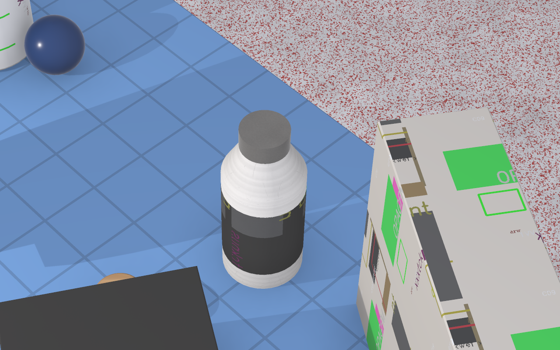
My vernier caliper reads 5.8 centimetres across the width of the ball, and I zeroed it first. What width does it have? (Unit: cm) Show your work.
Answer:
Real size = 5.8 cm (given)
Answer: 5.8 cm
